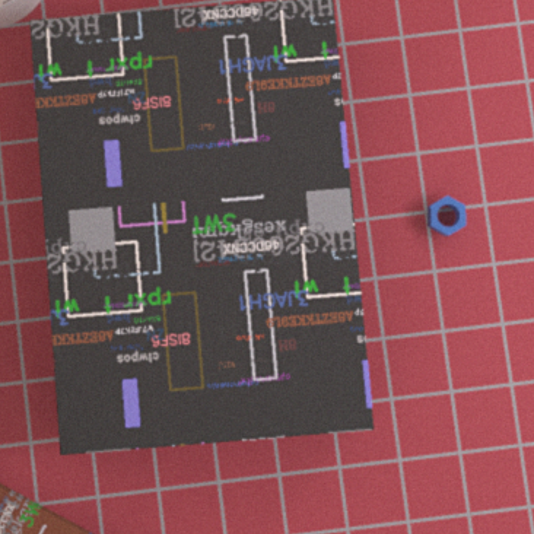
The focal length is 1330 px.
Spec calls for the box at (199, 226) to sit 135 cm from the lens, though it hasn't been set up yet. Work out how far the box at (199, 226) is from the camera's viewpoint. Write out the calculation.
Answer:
Real span ≈ 15.7 cm
Opposite edges: (45, 237), (352, 212)
Span in pixels = √((352 - 45)² + (237 - 212)²) = 308 px
Distance from the camera = focal length · real span / span in pixels = 1330 · 15.7 / 308 = 67.8 cm
